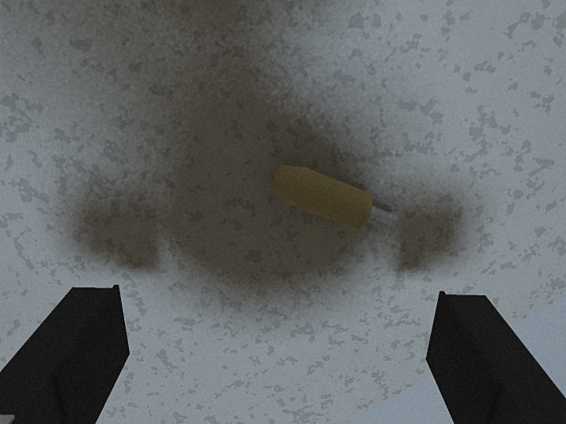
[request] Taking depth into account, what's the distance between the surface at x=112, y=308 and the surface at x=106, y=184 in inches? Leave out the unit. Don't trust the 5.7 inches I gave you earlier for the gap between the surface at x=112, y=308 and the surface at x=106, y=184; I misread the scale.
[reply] 1.7
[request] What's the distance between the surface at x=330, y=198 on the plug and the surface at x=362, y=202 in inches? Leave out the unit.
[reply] 0.4
